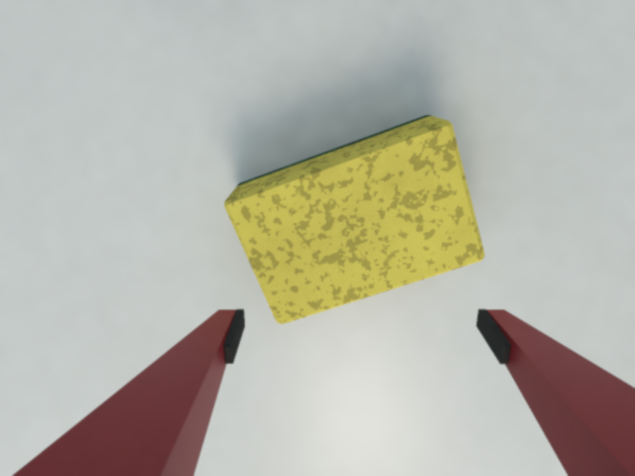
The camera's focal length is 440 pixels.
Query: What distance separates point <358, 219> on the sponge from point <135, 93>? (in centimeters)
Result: 11 centimetres
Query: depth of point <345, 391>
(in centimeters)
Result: 23.8 centimetres
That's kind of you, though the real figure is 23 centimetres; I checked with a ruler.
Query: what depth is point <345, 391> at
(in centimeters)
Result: 23 centimetres
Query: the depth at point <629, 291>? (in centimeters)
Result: 21 centimetres
